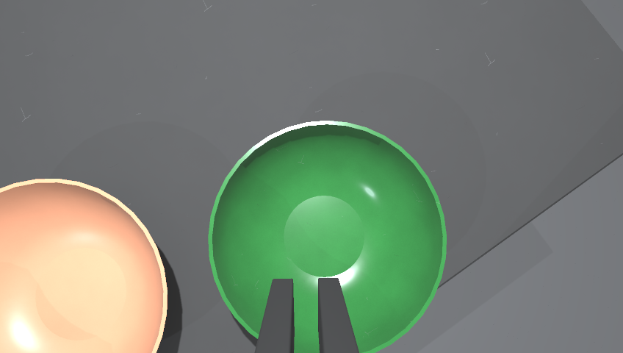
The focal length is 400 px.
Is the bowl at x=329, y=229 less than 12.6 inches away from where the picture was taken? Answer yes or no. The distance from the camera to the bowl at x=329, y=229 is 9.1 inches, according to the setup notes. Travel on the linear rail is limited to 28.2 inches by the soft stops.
Yes.

